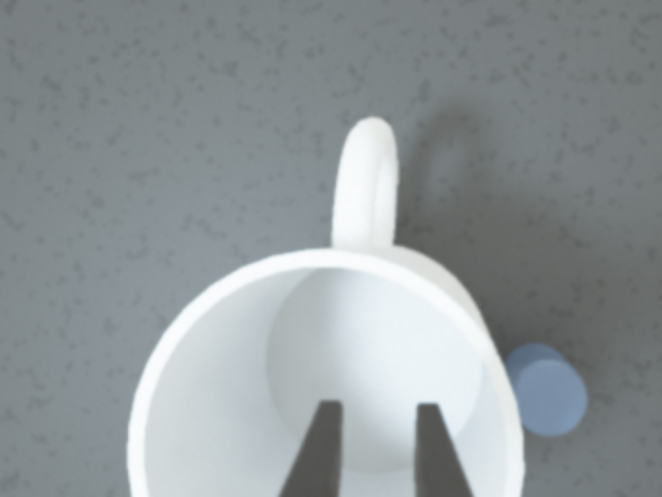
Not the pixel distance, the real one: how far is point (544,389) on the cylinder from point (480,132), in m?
About 0.093 m.
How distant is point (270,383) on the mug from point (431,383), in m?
About 0.058 m.
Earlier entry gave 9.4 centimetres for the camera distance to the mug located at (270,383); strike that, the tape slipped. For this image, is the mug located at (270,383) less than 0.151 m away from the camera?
No.
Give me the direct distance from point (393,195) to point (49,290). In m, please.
About 0.141 m.
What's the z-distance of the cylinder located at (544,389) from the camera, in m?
About 0.214 m.
